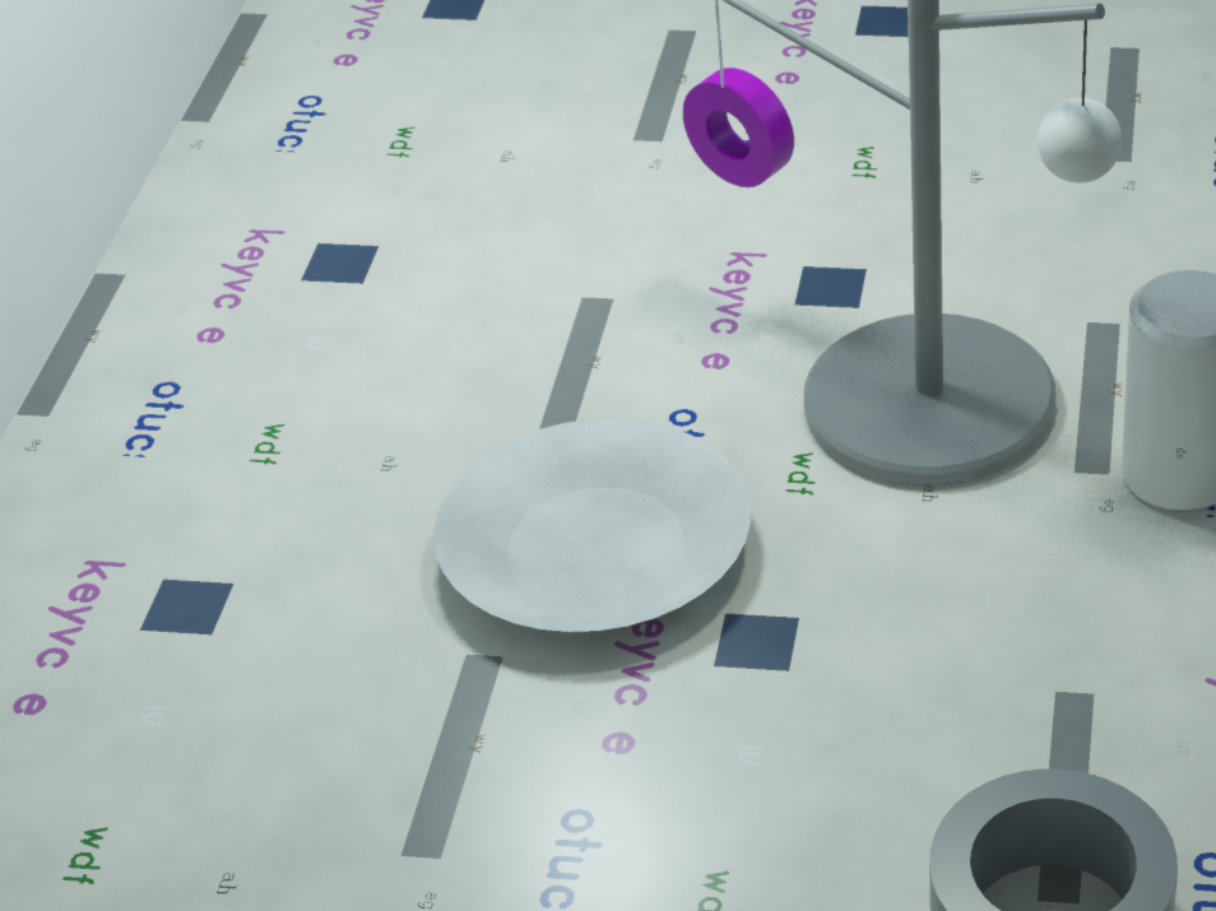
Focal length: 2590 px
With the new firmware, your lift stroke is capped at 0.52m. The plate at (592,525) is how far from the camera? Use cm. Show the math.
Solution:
Real size ≈ 17.0 cm
Edge pixels: (435, 548), (749, 501)
Size in the image = √((749 − 435)² + (548 − 501)²) = 317 px
Depth = focal length × real size ÷ size in the image = 2590 × 17.0 ÷ 317 = 138.9 cm
